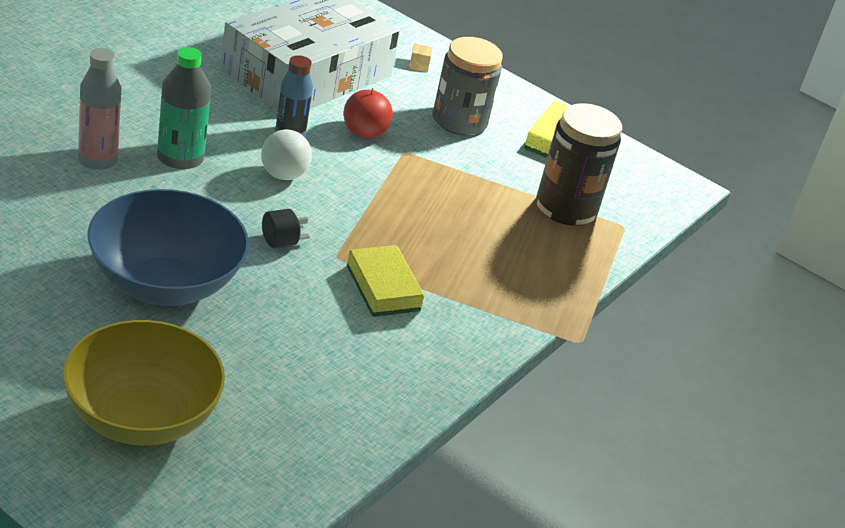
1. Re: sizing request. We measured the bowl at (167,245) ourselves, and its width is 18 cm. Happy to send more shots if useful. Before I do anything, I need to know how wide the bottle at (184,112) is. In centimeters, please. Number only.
6
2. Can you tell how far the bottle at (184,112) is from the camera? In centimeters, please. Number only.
180
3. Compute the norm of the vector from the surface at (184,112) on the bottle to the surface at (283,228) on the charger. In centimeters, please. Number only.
21
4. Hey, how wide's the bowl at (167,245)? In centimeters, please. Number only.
18
